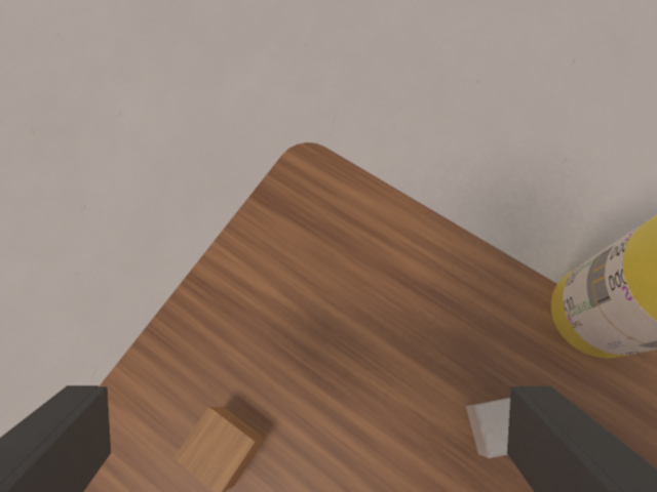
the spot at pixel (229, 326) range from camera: 24.5 cm.
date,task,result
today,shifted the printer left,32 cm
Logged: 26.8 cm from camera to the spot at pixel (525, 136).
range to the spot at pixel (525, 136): 26.8 cm.
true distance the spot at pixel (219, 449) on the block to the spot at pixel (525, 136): 21.4 cm.
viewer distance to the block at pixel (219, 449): 20.5 cm.
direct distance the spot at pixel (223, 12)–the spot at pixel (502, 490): 29.8 cm.
